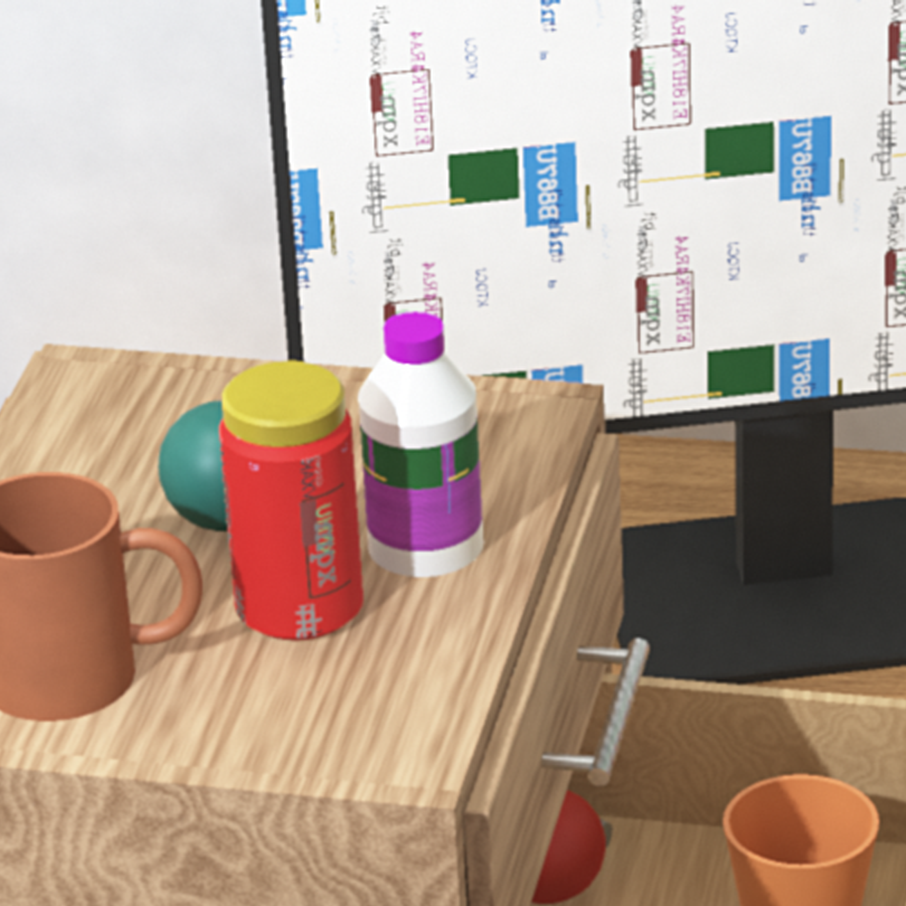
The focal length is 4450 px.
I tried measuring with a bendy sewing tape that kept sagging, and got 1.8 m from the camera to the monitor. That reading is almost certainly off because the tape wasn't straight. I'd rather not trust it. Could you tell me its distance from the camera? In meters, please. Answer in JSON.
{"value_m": 2.55}
